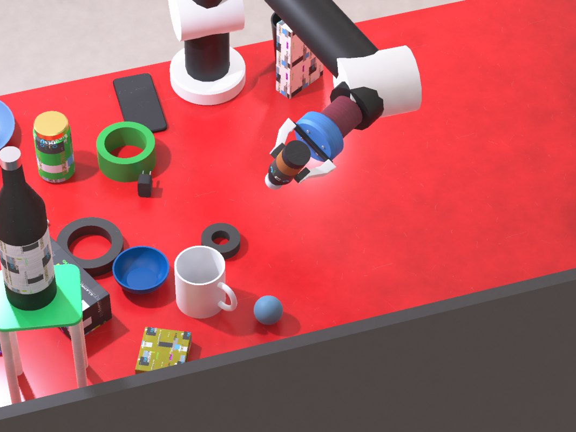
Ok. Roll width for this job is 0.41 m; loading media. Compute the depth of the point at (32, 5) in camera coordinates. Approximately 4.7 m
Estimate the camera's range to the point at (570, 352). Approximately 2.6 m
